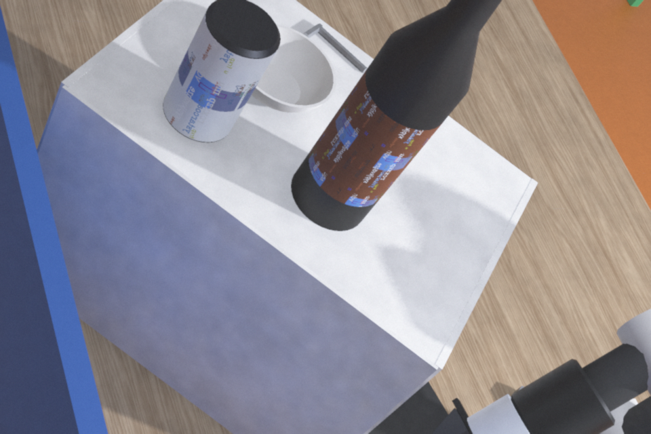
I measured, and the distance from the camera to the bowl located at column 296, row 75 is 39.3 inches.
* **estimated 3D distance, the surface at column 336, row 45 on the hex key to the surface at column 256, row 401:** 14.7 inches.
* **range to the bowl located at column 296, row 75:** 39.3 inches.
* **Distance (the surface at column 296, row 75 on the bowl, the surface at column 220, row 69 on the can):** 7.1 inches.
